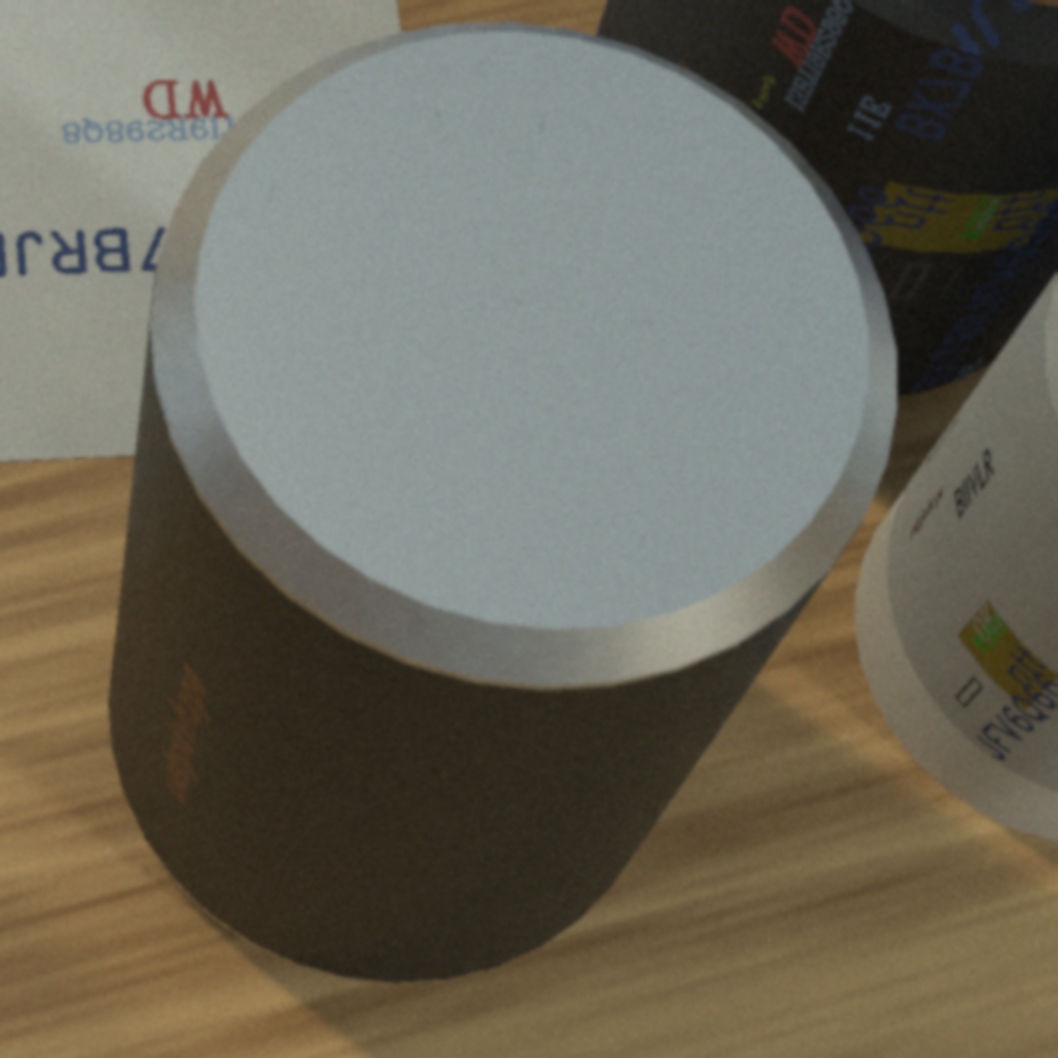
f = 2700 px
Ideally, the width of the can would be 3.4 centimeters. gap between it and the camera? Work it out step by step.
Physical size ≈ 7.2 cm
Opposite edges: (135, 468), (845, 546)
Size in the image = √((845 - 135)² + (546 - 468)²) = 714 px
Distance from the camera = focal length · physical size / size in the image = 2700 · 7.2 / 714 = 27.2 cm
